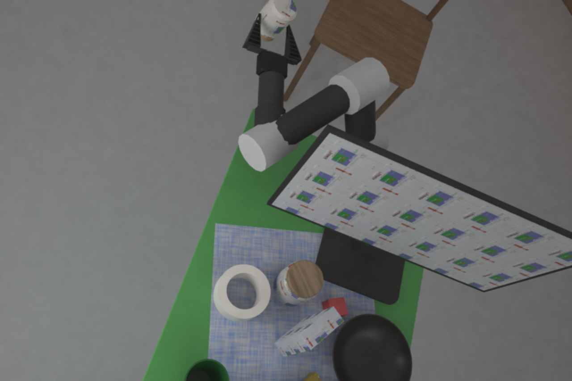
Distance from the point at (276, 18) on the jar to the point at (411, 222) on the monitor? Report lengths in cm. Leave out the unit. 50.3
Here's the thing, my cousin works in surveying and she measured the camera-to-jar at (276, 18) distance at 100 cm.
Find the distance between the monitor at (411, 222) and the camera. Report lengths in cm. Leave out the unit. 92.4
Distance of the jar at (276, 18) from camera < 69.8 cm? no
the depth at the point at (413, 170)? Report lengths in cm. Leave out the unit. 77.3
